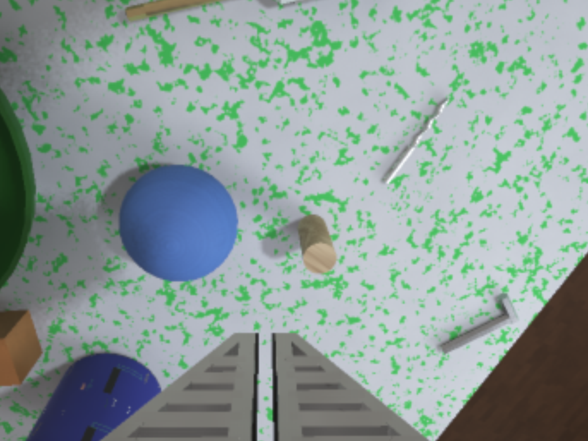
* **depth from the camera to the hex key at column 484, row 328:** 13.9 in
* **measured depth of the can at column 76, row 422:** 11 in
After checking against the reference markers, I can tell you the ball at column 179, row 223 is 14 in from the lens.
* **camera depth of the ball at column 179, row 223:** 14 in
